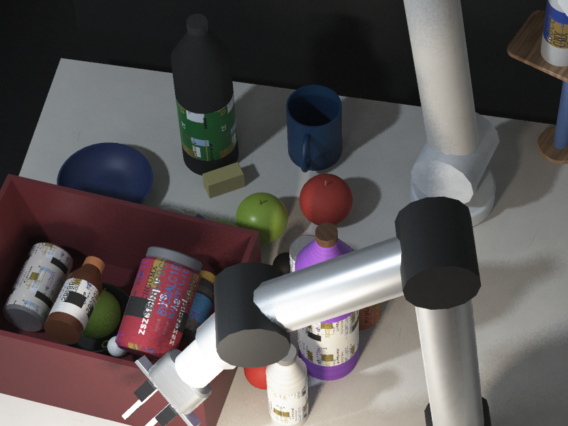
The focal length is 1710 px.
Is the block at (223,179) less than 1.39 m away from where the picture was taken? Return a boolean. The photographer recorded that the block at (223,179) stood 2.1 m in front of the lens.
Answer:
False
